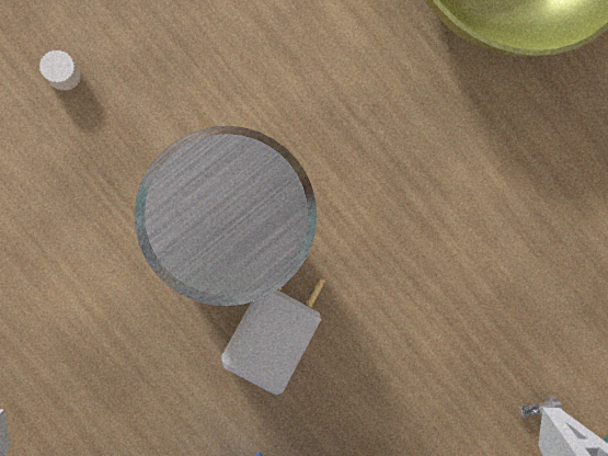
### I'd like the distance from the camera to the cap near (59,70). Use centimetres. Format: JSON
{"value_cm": 31.5}

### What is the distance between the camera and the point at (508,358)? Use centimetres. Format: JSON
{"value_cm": 35.7}

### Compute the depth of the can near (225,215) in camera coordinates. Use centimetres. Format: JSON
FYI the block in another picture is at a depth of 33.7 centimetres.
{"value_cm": 21.7}

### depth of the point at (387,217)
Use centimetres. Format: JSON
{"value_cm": 35.2}

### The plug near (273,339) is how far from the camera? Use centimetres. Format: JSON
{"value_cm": 31.2}

